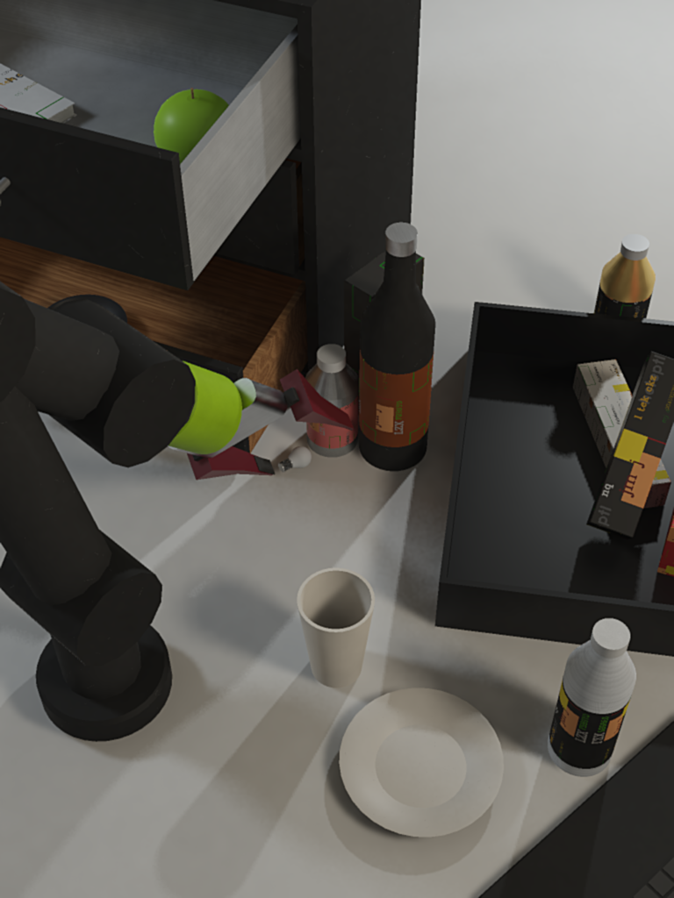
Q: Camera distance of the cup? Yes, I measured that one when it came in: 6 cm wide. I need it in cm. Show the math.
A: Physical span = 6.0 cm (as stated)
Opposite edges: (303, 634), (370, 620)
Apparent span = sqrt((370 - 303)^2 + (634 - 620)^2) = 68 px
Focal length: about 1280 px
Depth = focal length * physical span / apparent span = 1280 * 6.0 / 68 = 112.9 cm
